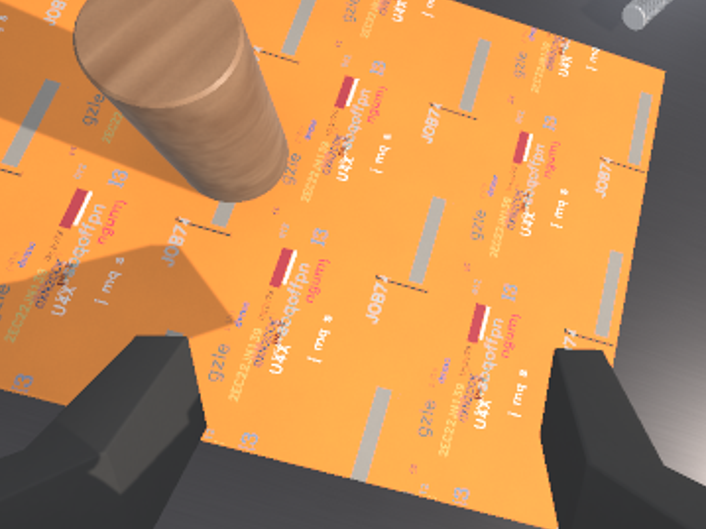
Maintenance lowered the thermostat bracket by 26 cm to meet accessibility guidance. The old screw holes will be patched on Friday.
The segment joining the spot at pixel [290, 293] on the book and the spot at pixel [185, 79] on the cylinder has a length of 7.5 cm.
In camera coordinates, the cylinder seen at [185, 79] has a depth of 12 cm.
